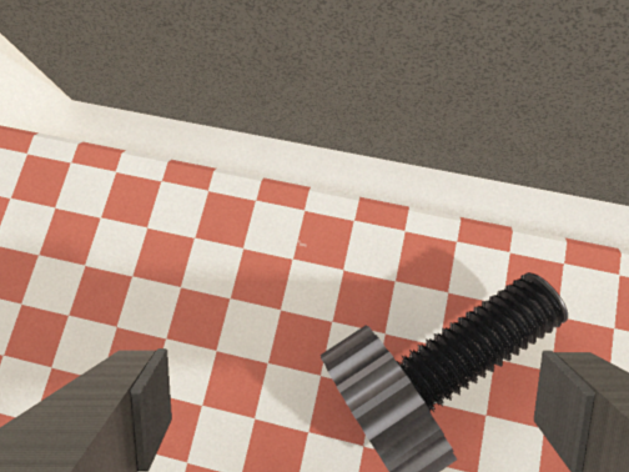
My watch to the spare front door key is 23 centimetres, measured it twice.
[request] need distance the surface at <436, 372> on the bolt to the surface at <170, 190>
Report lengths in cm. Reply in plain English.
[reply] Approximately 9.9 centimetres.
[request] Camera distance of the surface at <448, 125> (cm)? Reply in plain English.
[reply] It's 72.7 centimetres away.
